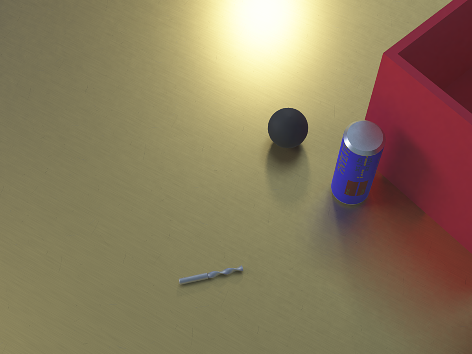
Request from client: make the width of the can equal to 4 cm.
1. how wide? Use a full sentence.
Width-wise, the can comes in at 5.2 cm.
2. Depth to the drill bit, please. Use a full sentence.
The camera sees the drill bit at a depth of 108.8 cm.
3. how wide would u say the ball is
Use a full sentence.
Edge to edge, the ball spans 5.5 cm.
